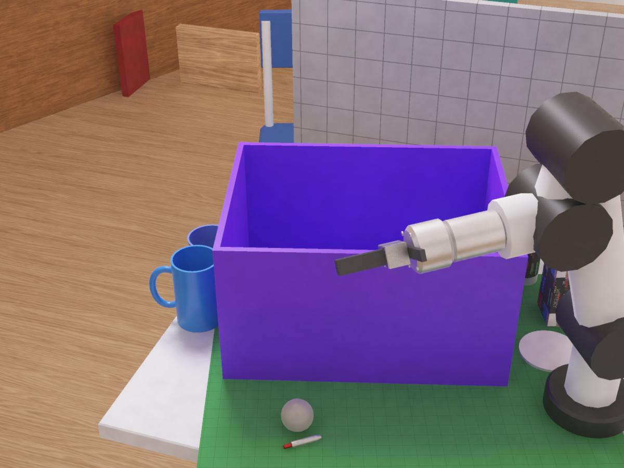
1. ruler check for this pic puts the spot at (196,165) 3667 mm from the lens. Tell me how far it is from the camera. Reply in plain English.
3667 mm.
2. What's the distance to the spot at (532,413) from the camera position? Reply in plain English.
The depth is 1186 mm.
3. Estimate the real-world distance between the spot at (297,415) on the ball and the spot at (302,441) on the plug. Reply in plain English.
35 mm
